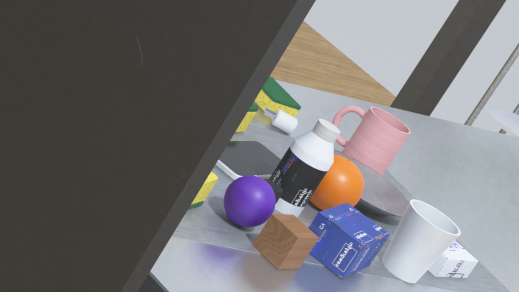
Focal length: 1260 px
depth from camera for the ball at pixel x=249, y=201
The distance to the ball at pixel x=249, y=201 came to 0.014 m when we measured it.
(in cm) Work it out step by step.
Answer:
0.014 m can't be right, so I'll go by the picture.
Actual size ≈ 5.5 cm
Opposite edges: (231, 183), (267, 219)
Size in the image = √((267 − 231)² + (219 − 183)²) = 51 px
Distance from the camera = focal length × actual size ÷ size in the image = 1260 × 5.5 ÷ 51 = 135.9 cm
